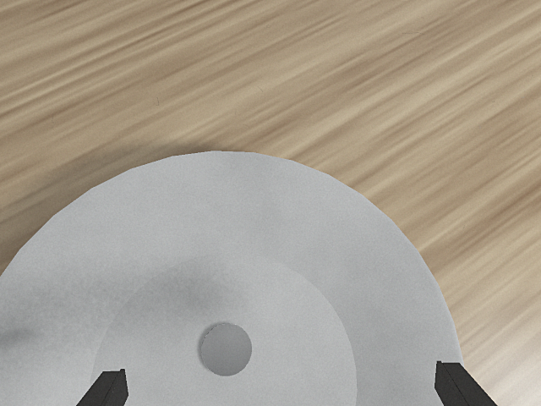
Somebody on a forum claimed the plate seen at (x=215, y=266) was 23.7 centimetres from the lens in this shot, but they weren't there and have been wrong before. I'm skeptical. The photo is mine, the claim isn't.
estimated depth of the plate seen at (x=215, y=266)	21 centimetres.
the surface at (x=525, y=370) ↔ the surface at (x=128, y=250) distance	21.8 centimetres.
